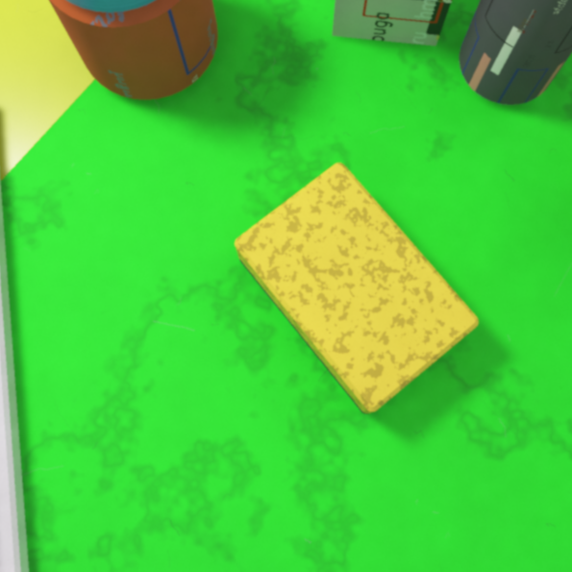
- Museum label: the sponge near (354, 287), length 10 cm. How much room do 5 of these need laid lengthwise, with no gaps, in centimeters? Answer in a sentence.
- It works out to 50 cm.
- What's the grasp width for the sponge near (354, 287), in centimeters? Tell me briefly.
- 6.7 cm wide.
